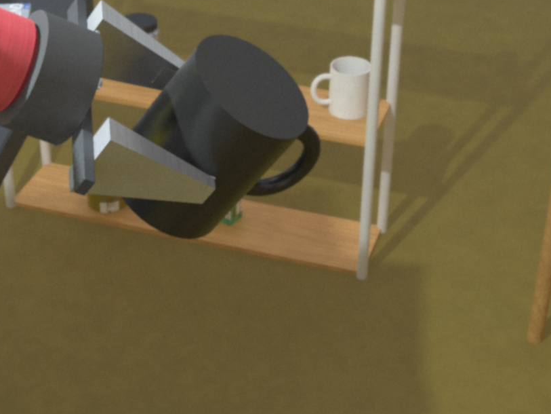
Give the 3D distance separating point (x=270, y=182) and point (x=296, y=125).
73 mm
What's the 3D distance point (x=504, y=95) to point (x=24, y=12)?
1930 mm
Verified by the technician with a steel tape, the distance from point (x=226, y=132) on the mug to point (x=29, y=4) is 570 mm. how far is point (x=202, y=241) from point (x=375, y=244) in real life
309 mm
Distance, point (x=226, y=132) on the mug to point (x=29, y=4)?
570 mm
